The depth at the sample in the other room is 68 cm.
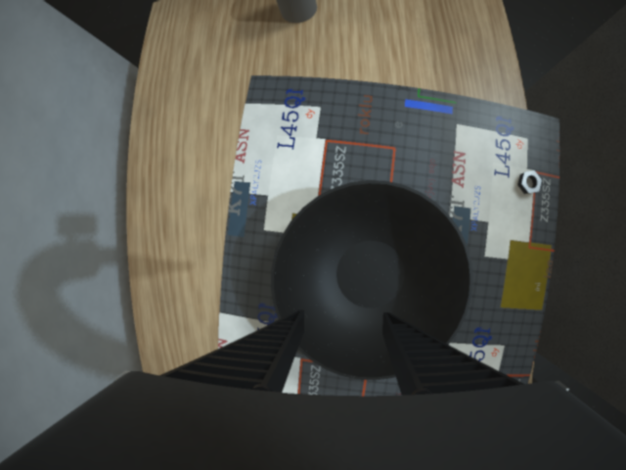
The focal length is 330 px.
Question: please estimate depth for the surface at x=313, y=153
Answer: Approximately 38.3 cm.

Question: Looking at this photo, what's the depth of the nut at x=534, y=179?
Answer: 33.7 cm or so.

